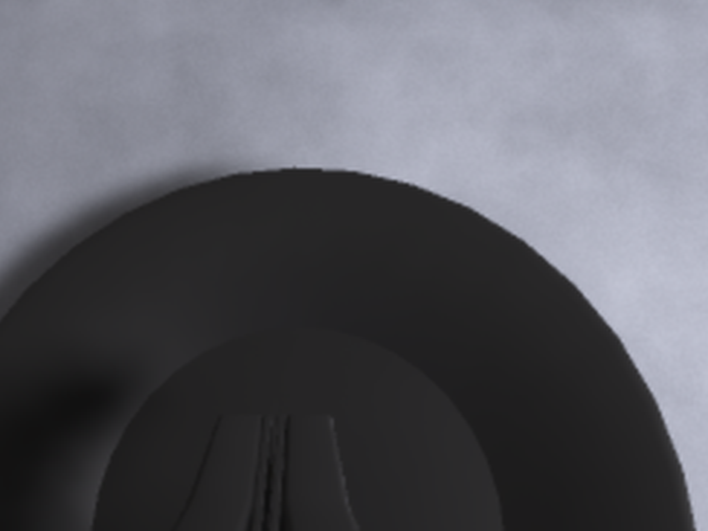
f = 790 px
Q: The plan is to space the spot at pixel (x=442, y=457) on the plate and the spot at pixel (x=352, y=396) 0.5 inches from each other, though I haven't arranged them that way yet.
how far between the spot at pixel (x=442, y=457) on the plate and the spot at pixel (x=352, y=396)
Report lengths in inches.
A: 1
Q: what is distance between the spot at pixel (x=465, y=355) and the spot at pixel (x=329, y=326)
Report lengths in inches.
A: 1.3
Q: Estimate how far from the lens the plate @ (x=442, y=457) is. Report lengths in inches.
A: 7.4
